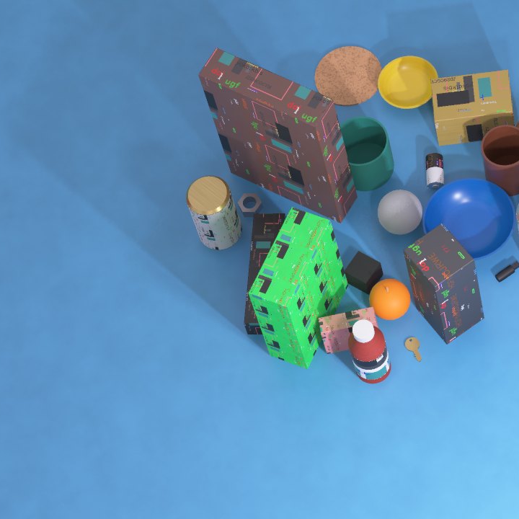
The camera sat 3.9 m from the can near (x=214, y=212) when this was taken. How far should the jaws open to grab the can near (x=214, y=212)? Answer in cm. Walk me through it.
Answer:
Depth ≈ 390.0 cm (as stated)
Endpoints: (193, 219), (234, 205)
Span in pixels = √((234 − 193)² + (219 − 205)²) = 43 px
Focal length ≈ 2650 px
Real span = depth × span in pixels ÷ focal length = 390.0 × 43 ÷ 2650 = 6.3 cm
